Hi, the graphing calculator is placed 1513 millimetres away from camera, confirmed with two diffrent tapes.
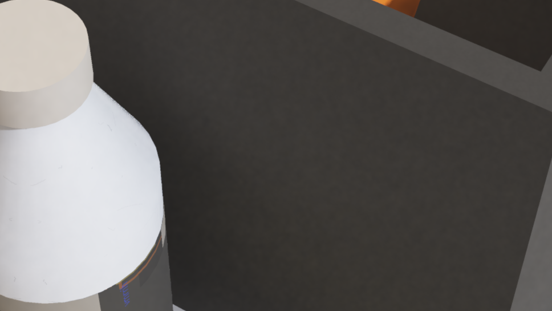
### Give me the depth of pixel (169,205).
Somewhere near 419 millimetres.

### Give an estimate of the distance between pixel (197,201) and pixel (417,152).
Estimated: 96 millimetres.

